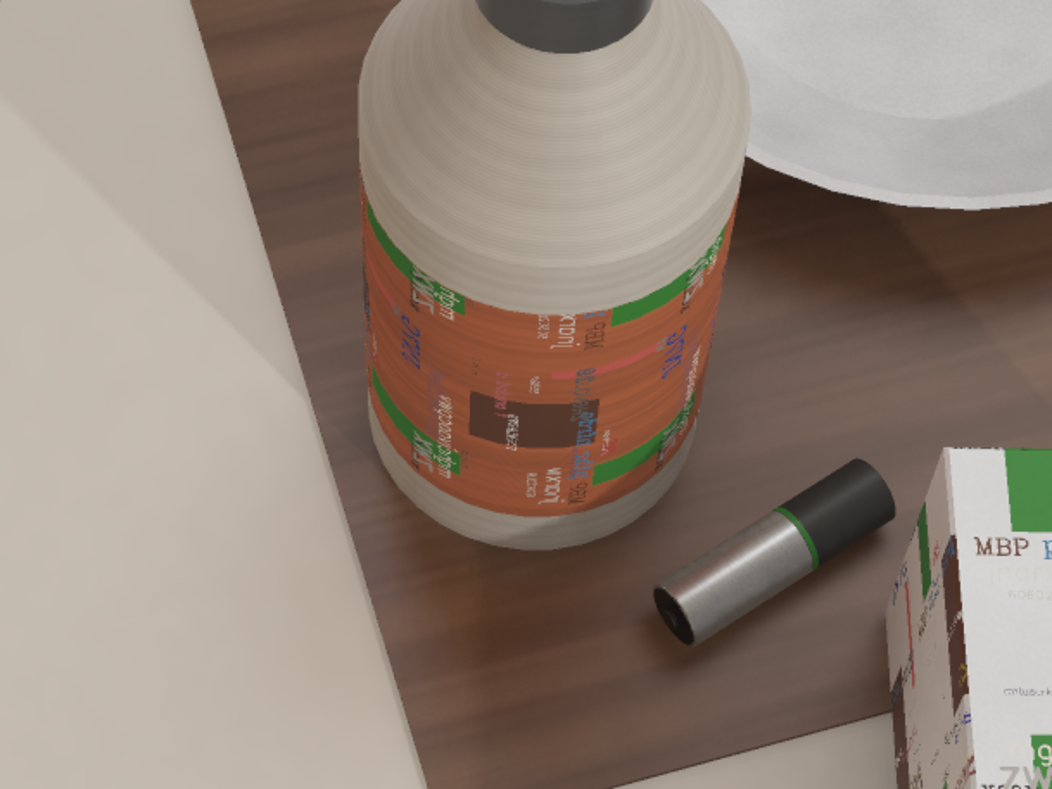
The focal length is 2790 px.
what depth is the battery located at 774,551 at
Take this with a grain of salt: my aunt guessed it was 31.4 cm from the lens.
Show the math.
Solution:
Actual size ≈ 1.4 cm
Edges: (756, 522), (794, 582)
Size in the image = √((794 − 756)² + (582 − 522)²) = 71 px
Distance from the camera = focal length × actual size / size in the image = 2790 × 1.4 / 71 = 55.0 cm
